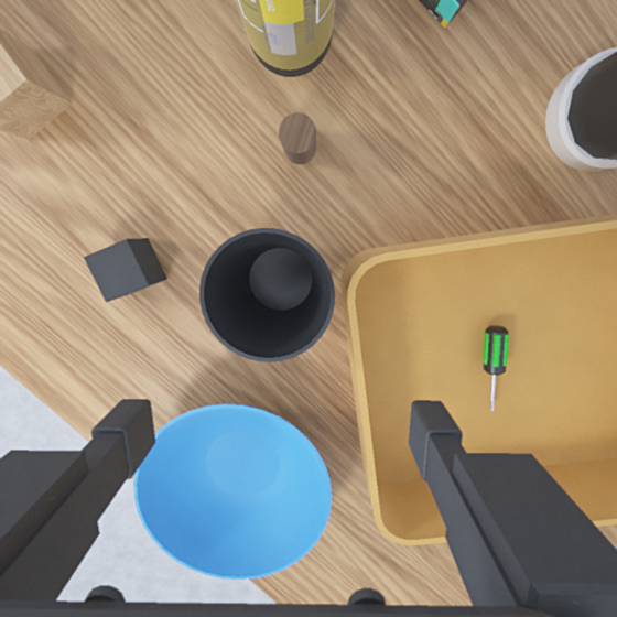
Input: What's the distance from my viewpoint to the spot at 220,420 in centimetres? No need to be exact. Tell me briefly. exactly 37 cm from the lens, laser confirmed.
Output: 37 cm.
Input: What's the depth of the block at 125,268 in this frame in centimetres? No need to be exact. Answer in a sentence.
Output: The camera is 31 cm from the block at 125,268.
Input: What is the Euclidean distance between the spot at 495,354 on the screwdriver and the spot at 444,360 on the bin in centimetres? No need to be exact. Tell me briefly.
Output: 5 cm
